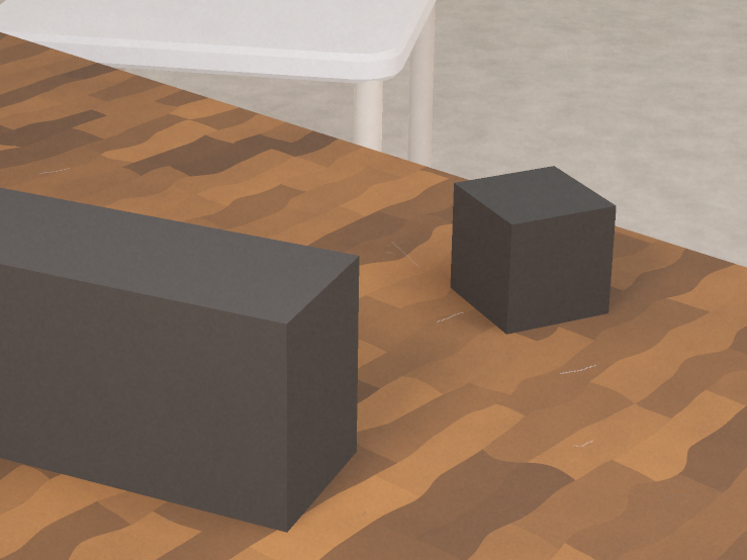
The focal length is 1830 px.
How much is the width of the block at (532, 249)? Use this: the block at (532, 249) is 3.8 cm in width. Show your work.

Physical size ≈ 3.8 cm, as given
Answer: 3.8 cm
